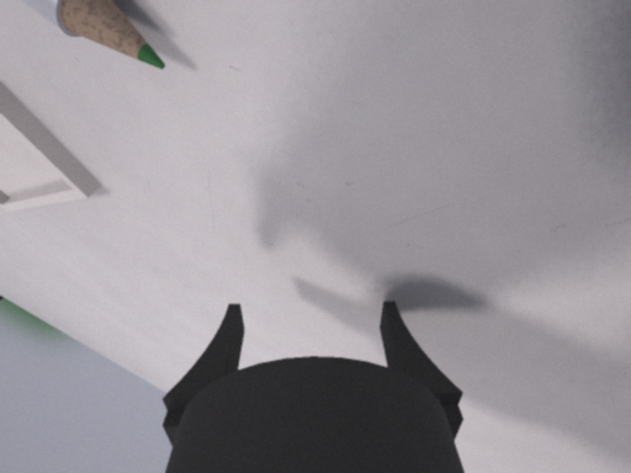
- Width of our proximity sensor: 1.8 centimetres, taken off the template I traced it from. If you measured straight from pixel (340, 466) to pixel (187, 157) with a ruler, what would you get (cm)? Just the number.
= 11.9
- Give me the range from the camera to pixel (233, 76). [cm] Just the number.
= 10.4
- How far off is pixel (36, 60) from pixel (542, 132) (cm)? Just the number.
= 17.5
